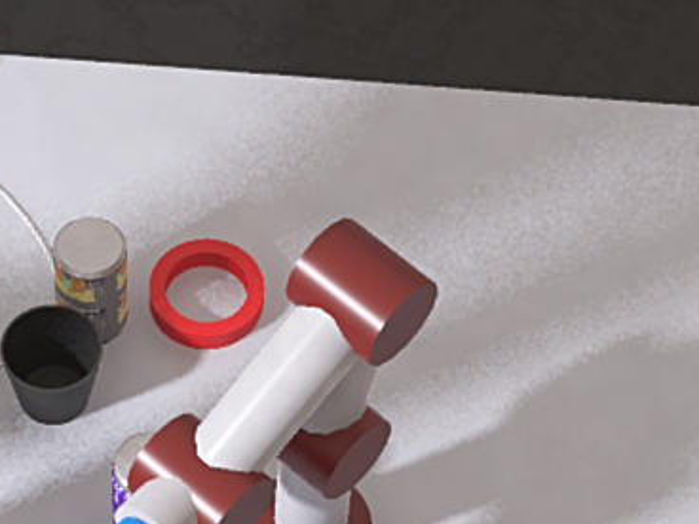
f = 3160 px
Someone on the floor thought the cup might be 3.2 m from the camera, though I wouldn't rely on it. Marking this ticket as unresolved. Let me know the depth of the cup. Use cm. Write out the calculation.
Actual size: about 8.4 cm
Edge pixels: (4, 364), (97, 364)
Size in the image = 97 - 4 = 93 px
Depth = focal length * actual size / size in the image = 3160 * 8.4 / 93 = 285.4 cm
